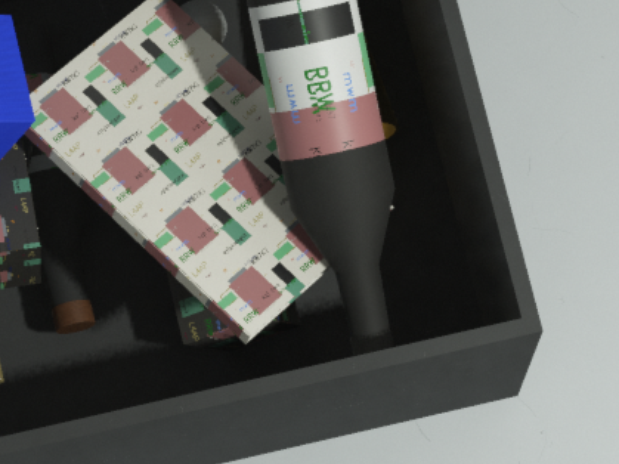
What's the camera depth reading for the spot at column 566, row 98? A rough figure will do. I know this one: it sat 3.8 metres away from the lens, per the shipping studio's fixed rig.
3.8 metres
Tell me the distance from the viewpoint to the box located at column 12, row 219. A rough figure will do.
3.5 metres
